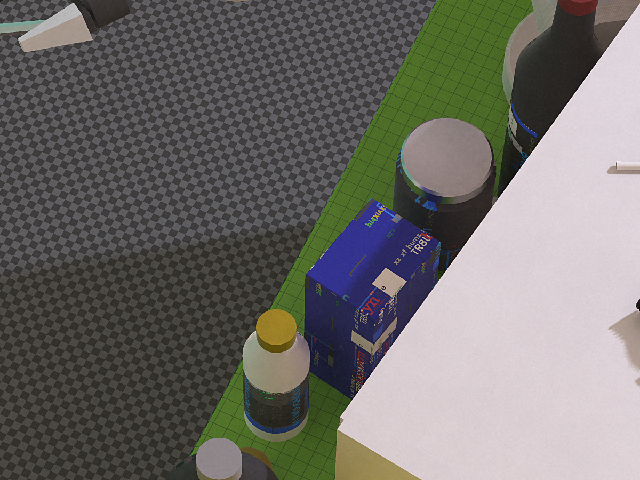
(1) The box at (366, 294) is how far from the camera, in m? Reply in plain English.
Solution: The camera is separated from the box at (366, 294) by 1.9 m.
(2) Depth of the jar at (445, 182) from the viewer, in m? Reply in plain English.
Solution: Along the camera's viewing axis, the jar at (445, 182) is 2 m out.
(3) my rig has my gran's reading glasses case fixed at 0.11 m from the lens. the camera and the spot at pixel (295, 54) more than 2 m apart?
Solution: Yes.
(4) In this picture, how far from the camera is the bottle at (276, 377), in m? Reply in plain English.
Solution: The bottle at (276, 377) is at a depth of 1.9 m.
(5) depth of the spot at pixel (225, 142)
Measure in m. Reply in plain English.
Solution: The range from the camera to the spot at pixel (225, 142) is 3 m.
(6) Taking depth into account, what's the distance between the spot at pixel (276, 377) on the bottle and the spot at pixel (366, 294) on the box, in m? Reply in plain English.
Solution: Taking depth into account, the spot at pixel (276, 377) on the bottle and the spot at pixel (366, 294) on the box are 0.1 m apart.
